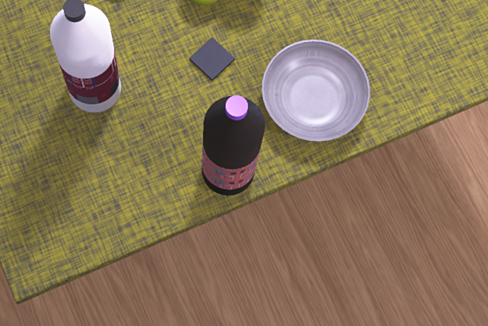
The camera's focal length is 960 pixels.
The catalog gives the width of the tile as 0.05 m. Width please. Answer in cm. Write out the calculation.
Real span ≈ 5.0 cm (given)
No estimate is needed, so the answer is 5.0 cm.
